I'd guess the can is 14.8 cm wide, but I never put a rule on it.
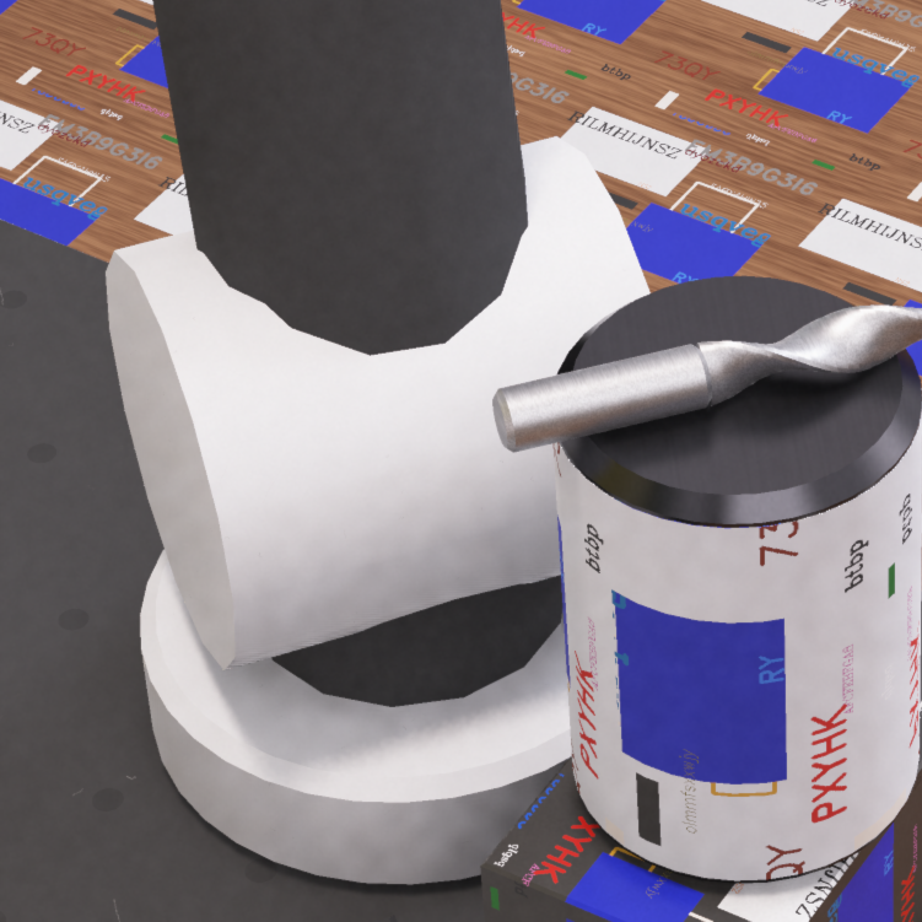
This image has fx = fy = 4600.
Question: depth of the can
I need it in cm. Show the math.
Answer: True span: about 7.2 cm
Edges: (565, 631), (919, 610)
Span in the image = sqrt((919 - 565)^2 + (631 - 610)^2) = 355 px
Depth = focal length * true span / span in the image = 4600 * 7.2 / 355 = 93.3 cm
